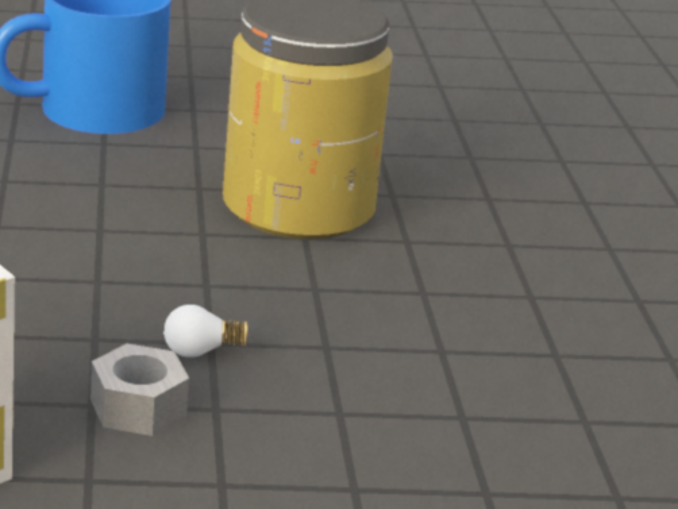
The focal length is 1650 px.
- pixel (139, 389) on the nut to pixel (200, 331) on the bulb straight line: 61 millimeters
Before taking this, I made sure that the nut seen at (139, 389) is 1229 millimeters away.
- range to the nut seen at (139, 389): 1229 millimeters
